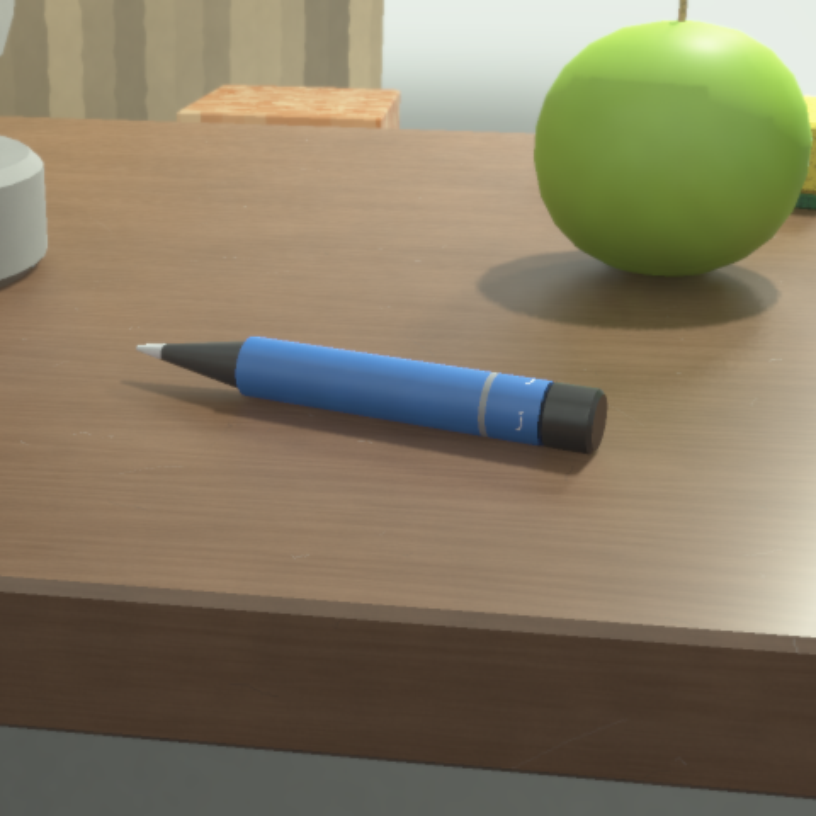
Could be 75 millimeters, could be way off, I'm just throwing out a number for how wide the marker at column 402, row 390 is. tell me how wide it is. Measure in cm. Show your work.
Depth: about 31.5 cm
Edge pixels: (366, 414), (375, 356)
Span in the image = sqrt((375 - 366)^2 + (414 - 356)^2) = 59 px
Focal length: about 1410 px
True span = depth * span in the image / focal length = 31.5 * 59 / 1410 = 1.3 cm
